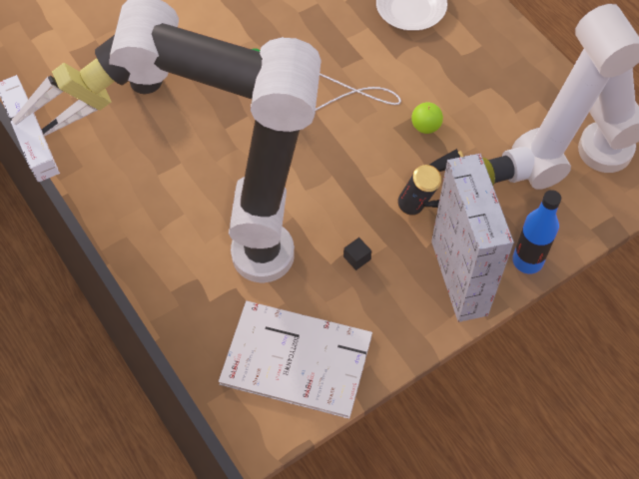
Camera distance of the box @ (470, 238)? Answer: Around 1.61 m.
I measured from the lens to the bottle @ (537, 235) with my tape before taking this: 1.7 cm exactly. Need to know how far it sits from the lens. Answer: It looks closer to 1.74 m, so I'd double-check that 1.7 cm.
